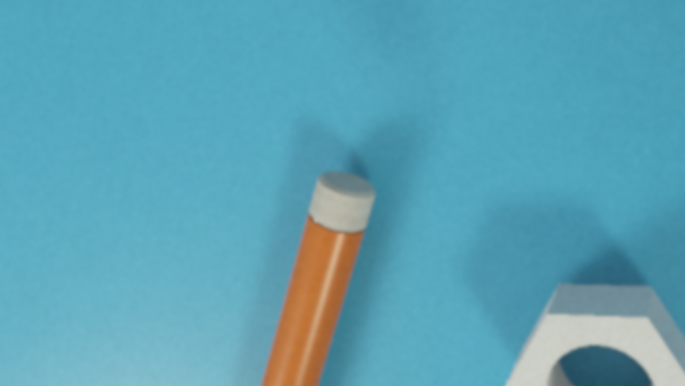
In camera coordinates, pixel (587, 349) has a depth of 8.2 inches.
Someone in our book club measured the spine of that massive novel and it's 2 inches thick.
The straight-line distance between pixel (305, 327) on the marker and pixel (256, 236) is 1.3 inches.
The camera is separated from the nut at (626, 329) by 7.2 inches.
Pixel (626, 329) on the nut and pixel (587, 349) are 1.1 inches apart.
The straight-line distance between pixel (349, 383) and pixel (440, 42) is 4 inches.
